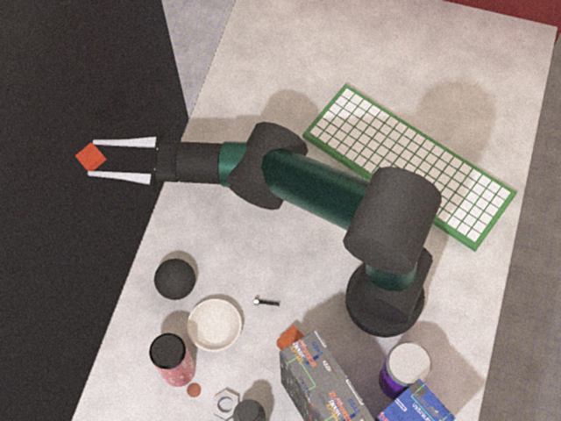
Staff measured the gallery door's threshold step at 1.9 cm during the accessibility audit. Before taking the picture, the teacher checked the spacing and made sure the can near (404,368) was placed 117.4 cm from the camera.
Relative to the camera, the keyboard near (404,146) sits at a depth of 143.2 cm.
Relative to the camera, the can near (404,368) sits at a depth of 117.4 cm.
